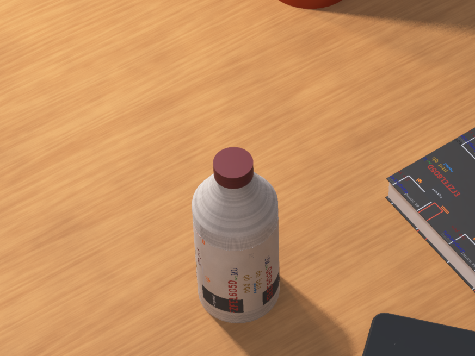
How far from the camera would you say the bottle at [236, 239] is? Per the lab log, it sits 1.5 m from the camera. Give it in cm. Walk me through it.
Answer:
Depth = 150.0 cm (from the question)
So the depth is 150.0 cm.
